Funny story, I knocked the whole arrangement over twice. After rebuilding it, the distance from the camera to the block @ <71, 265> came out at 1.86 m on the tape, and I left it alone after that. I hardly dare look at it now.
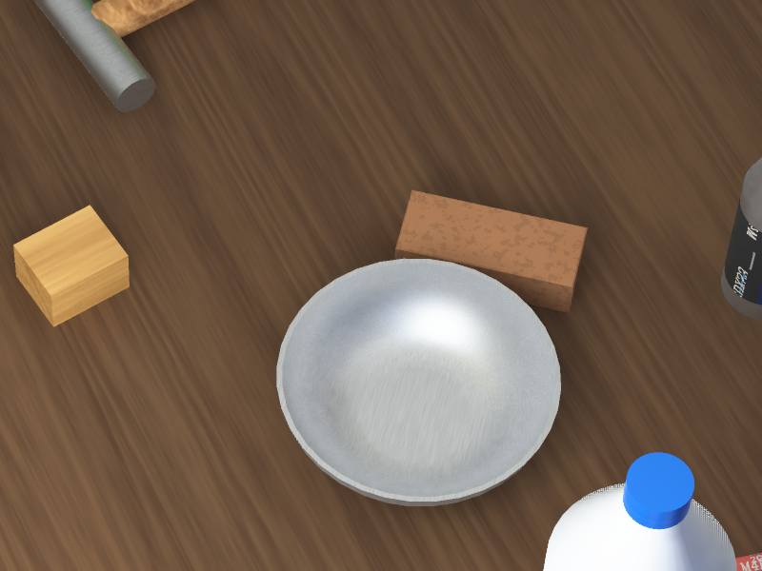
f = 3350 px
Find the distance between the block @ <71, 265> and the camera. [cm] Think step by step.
Depth ~ 186.0 cm (given)
No estimate is needed, so the answer is 186.0 cm.
